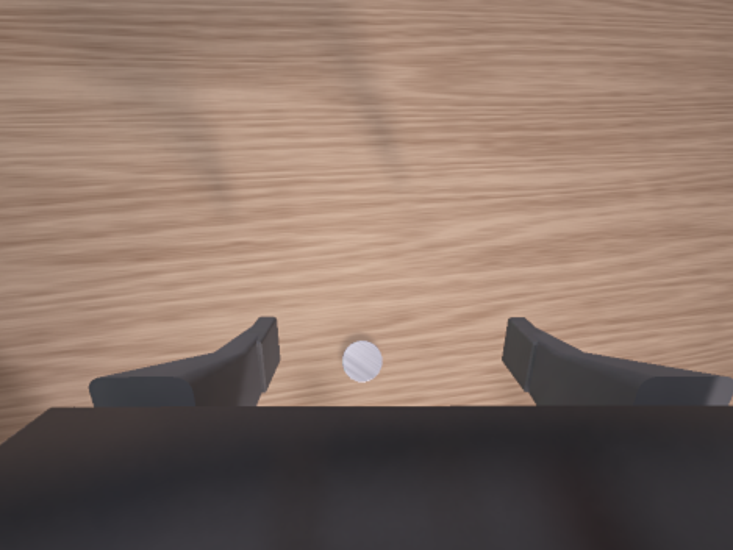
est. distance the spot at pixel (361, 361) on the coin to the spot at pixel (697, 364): 0.182 meters
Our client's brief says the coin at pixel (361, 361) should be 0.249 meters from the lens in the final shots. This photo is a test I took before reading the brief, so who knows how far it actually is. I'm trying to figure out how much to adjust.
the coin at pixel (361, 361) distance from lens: 0.15 meters
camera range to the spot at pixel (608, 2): 0.22 meters
